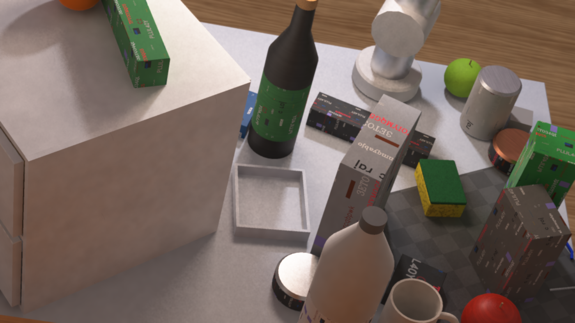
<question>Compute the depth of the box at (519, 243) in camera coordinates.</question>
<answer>approximately 1.53 meters</answer>
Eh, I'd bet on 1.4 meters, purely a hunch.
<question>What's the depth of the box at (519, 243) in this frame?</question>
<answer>approximately 1.53 meters</answer>
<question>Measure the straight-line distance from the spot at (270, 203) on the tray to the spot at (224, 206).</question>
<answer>approximately 0.07 meters</answer>
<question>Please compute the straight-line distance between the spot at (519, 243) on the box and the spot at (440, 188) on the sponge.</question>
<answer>approximately 0.21 meters</answer>
